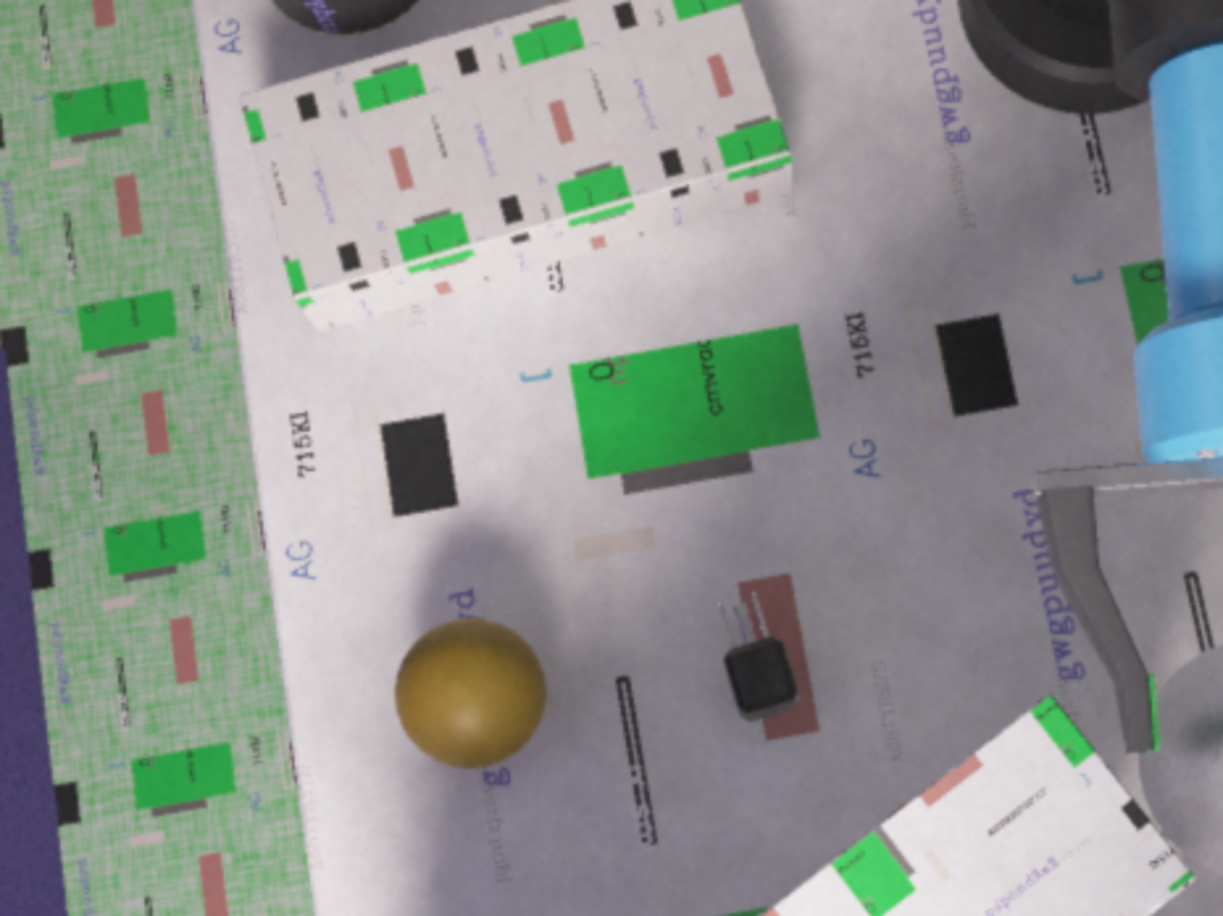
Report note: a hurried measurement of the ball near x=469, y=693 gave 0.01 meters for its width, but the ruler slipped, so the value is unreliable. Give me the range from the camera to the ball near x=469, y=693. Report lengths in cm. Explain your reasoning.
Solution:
Physical span: about 5.2 cm
Endpoints: (395, 693), (545, 693)
Span in the image = 545 - 395 = 150 px
Focal length: about 1850 px
Depth = focal length * physical span / span in the image = 1850 * 5.2 / 150 = 64.1 cm
